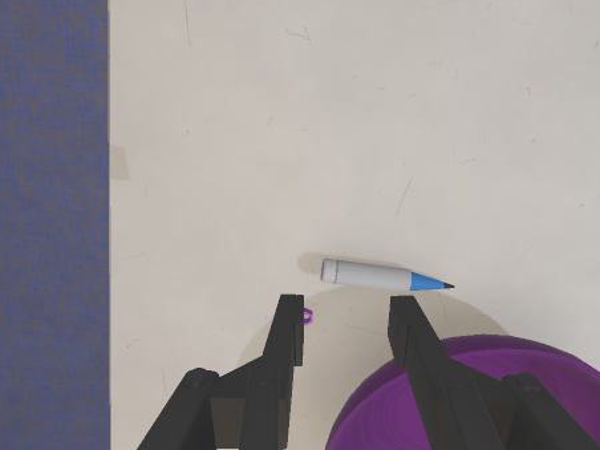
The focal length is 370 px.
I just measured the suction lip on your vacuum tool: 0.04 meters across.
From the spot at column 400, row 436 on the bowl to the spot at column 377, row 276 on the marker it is 0.146 meters.
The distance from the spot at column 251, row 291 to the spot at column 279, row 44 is 0.149 meters.
